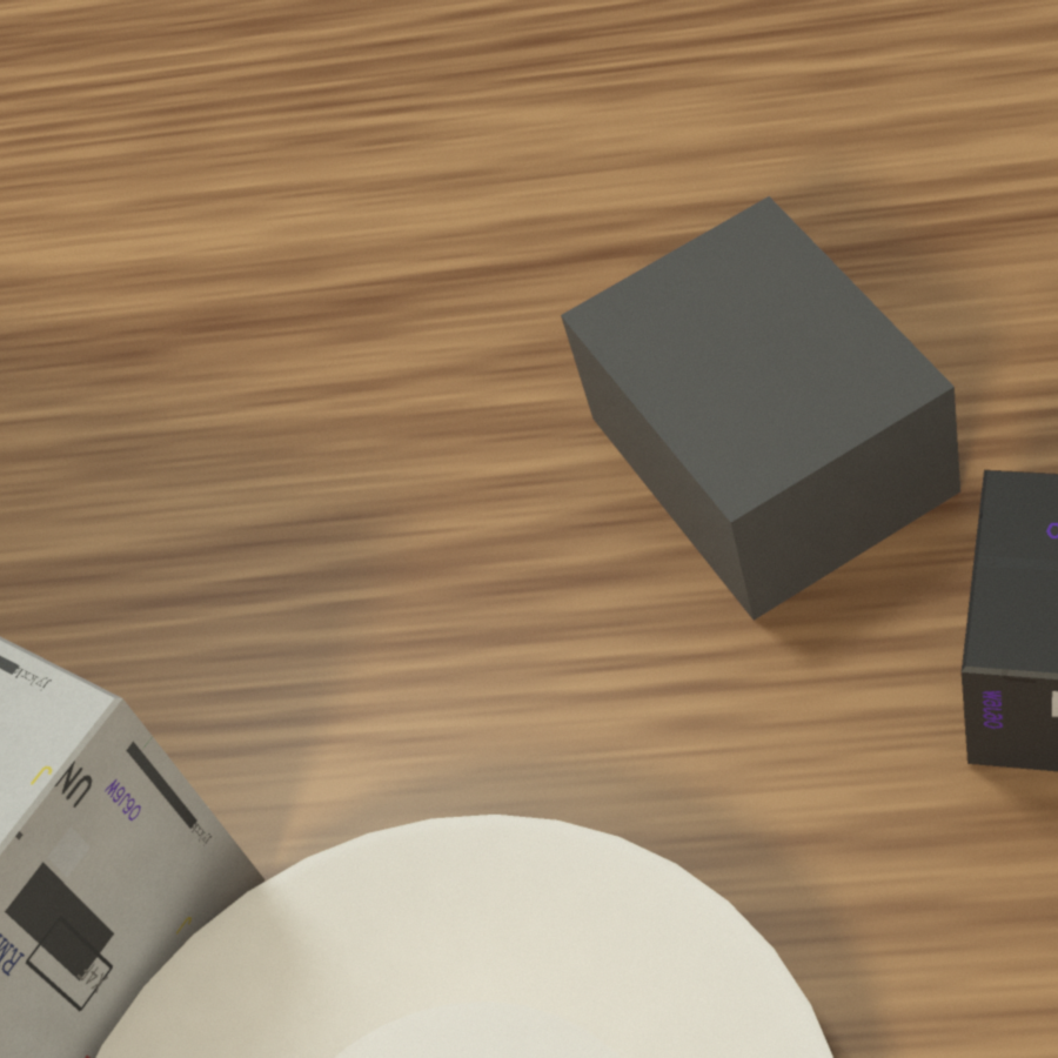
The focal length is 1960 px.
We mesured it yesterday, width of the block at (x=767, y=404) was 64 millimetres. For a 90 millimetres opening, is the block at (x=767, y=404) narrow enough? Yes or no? yes
